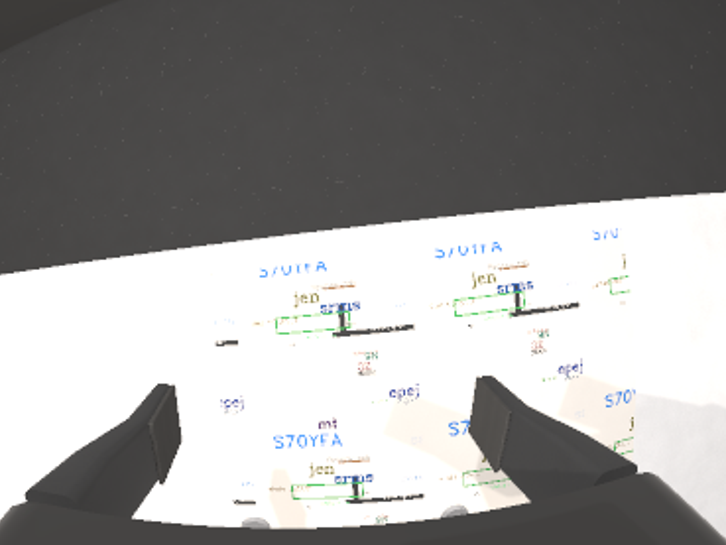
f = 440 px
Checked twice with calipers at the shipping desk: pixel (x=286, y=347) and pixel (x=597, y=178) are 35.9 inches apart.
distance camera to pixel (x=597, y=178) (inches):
34.6
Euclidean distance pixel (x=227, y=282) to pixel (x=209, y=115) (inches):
33.2
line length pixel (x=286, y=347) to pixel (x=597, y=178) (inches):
35.9
